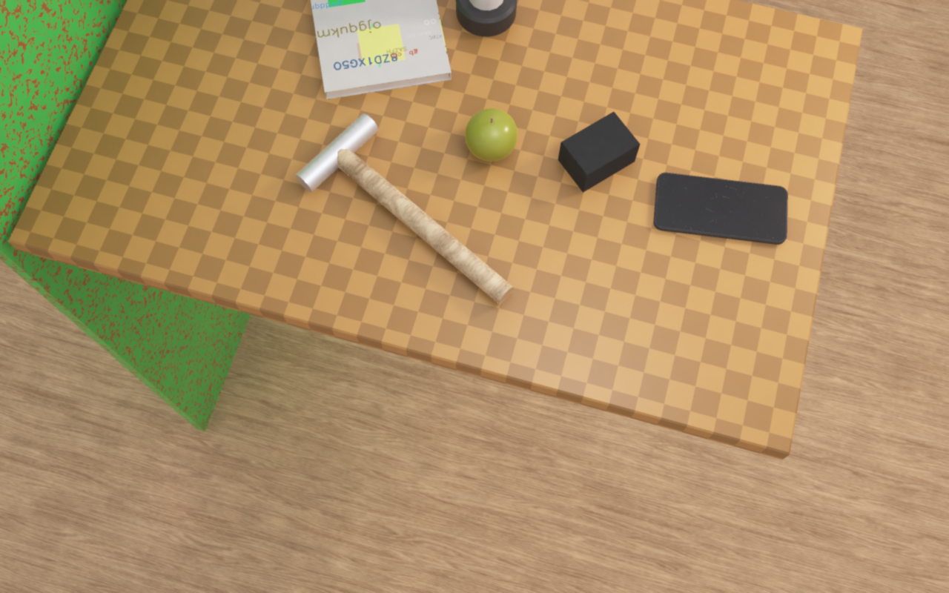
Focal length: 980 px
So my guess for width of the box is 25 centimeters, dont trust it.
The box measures 8 centimeters across.
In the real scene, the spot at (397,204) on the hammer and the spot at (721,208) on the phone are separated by 37 centimeters, point to point.
